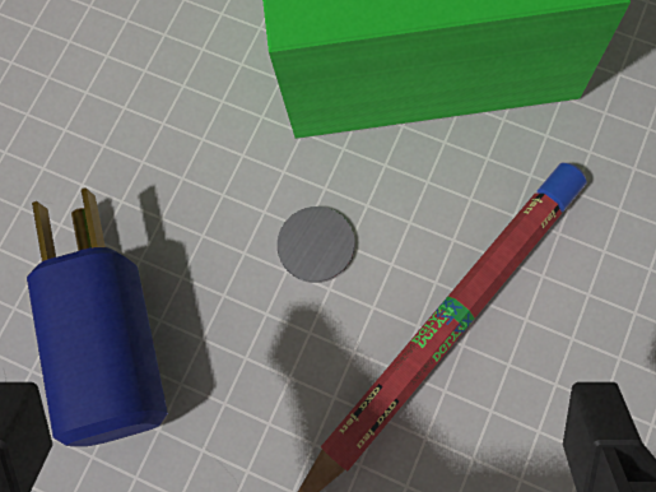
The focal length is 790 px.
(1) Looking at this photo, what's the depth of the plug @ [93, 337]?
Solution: About 7.4 in
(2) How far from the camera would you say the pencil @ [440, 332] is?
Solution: About 7.9 in
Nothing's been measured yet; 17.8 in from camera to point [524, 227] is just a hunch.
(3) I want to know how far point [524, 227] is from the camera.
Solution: About 8.1 in
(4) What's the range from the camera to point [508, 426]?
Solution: About 7.9 in
